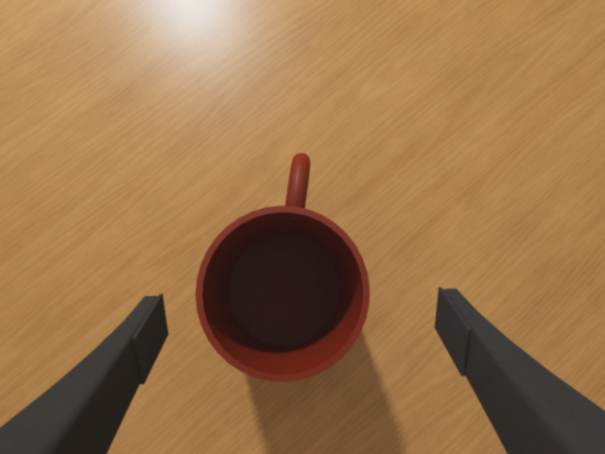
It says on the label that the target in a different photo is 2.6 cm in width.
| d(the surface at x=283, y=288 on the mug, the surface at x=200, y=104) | 13.8 cm |
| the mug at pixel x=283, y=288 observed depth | 27.1 cm |
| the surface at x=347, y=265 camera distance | 21.7 cm |
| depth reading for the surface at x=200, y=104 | 29 cm |
